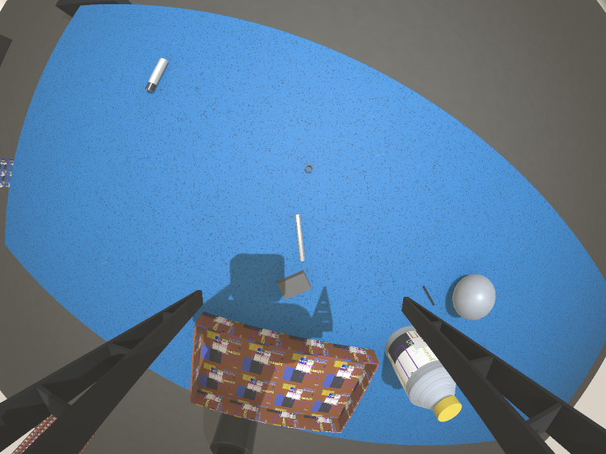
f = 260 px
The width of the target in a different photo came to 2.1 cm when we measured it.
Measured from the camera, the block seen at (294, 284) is 31.3 cm away.
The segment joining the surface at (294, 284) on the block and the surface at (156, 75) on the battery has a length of 34.5 cm.
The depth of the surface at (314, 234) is 31.8 cm.
